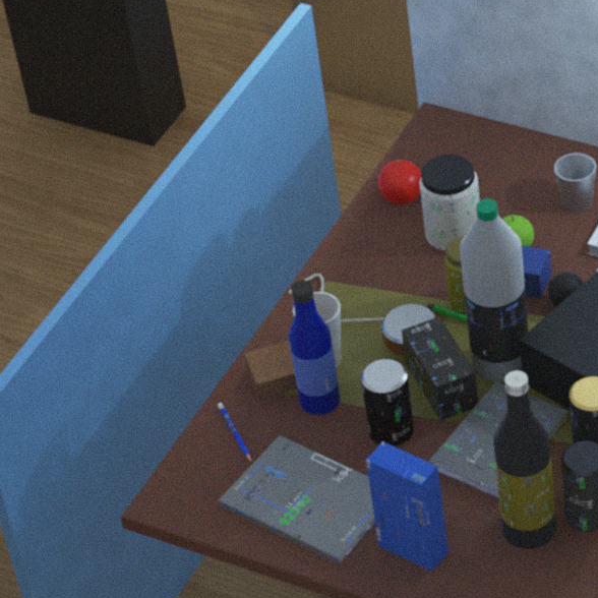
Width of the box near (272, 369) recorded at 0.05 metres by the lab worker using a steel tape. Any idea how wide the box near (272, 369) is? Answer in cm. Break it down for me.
True size = 5.0 cm (given)
There's nothing to calculate: the width is 5.0 cm.
